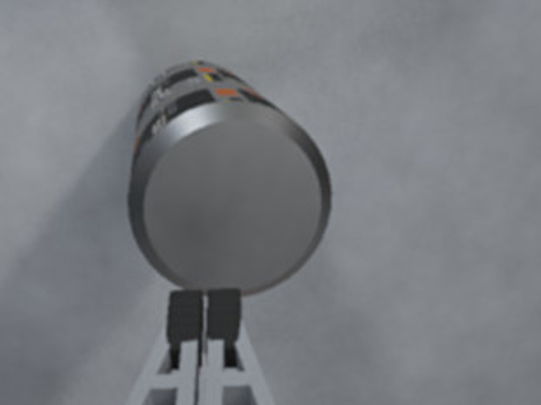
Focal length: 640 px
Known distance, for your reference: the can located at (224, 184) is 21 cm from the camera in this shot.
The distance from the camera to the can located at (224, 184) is 21 cm.
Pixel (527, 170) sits 42.9 cm from the camera.
